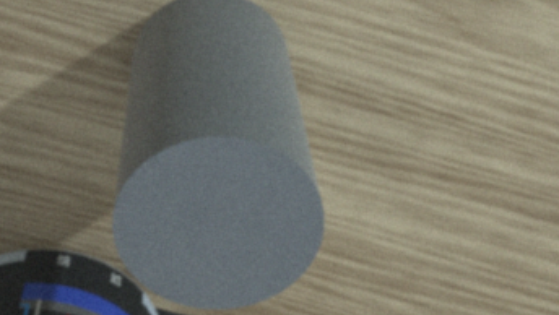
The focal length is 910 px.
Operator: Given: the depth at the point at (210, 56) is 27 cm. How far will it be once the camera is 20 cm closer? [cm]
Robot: 7
